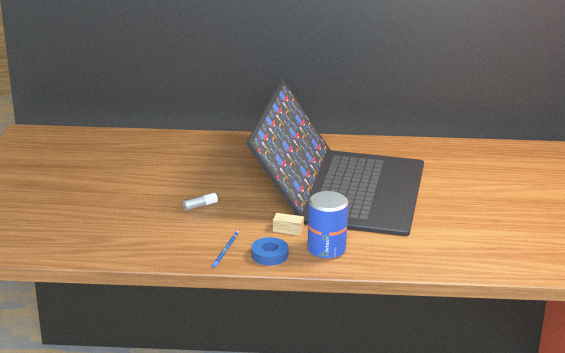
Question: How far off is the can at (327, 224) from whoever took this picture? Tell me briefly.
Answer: Estimated at 1.92 m.

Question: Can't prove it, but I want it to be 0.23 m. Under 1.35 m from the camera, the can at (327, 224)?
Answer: no

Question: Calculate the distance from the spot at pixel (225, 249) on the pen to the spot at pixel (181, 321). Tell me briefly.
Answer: I'd say 0.89 m.

